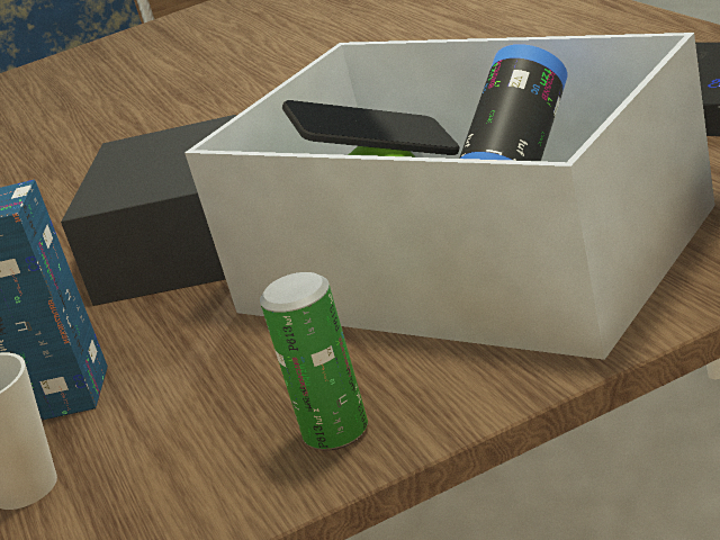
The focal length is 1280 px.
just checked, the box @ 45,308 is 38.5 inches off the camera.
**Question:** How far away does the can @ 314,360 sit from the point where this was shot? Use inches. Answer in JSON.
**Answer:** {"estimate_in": 33.7}

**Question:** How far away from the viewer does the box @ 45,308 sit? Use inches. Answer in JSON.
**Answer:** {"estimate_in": 38.5}

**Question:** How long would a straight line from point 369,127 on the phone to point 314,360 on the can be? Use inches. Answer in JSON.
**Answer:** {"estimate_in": 10.7}

